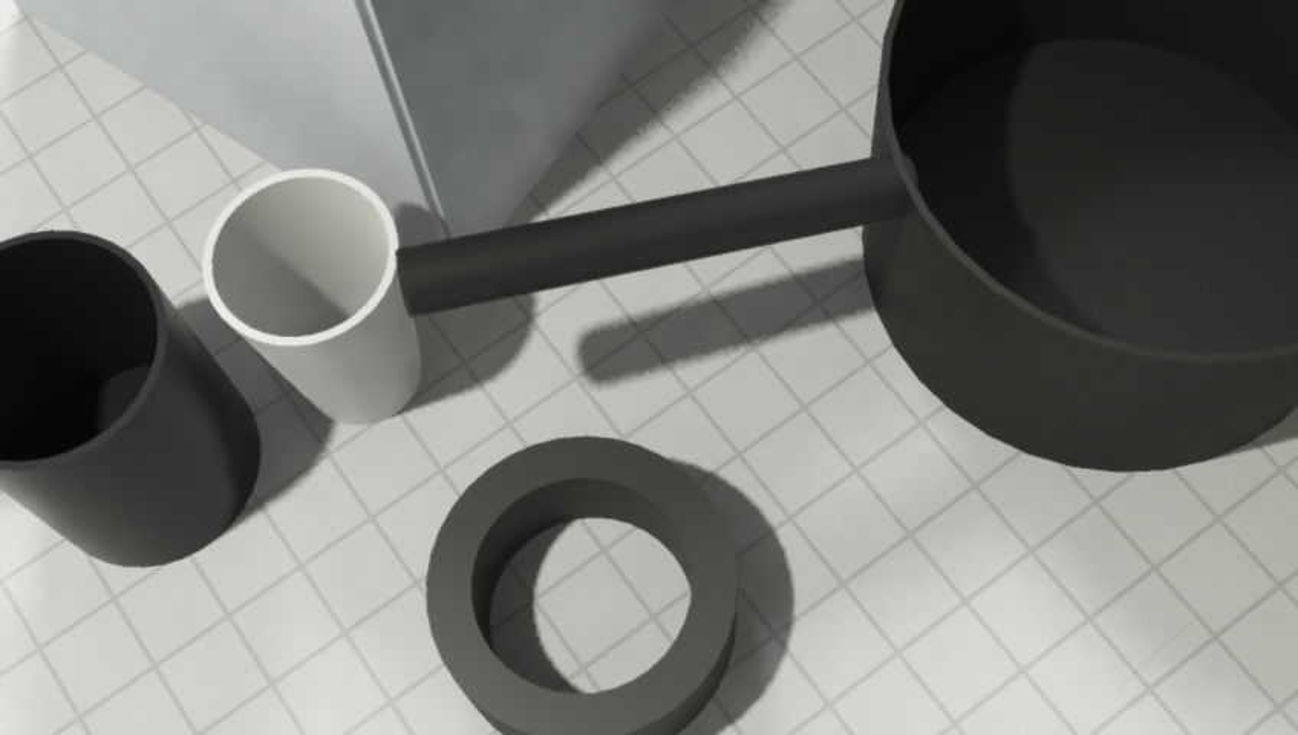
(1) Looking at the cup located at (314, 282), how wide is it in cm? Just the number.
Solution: 6.2
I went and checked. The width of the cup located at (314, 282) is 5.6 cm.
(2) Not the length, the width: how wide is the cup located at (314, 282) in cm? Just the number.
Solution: 5.6
